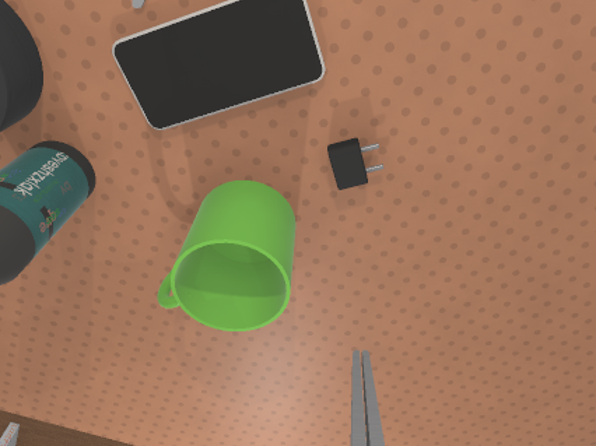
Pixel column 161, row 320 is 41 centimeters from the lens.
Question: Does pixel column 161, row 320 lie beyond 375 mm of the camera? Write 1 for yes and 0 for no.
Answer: 1

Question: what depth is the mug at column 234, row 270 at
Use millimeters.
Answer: 356 mm

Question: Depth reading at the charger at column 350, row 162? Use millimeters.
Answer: 302 mm

